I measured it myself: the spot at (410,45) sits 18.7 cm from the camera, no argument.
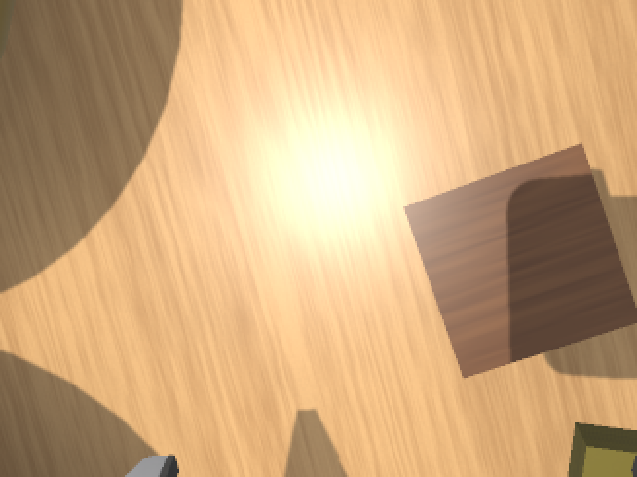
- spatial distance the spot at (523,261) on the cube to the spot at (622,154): 5.9 cm
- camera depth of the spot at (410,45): 18.7 cm
